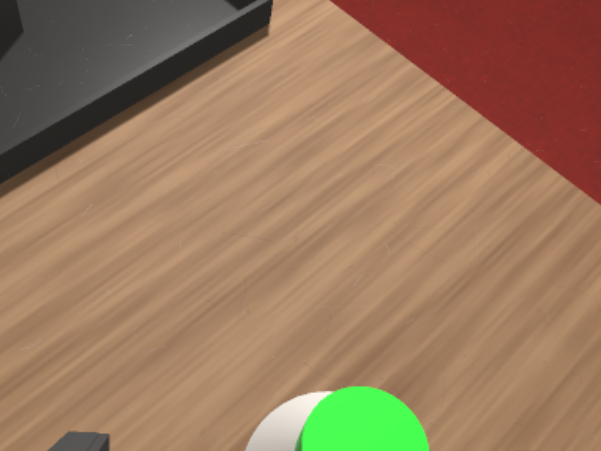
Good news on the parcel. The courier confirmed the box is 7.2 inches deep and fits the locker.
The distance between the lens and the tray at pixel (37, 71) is 14.3 inches.
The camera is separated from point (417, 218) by 13.9 inches.
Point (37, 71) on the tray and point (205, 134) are 3.6 inches apart.
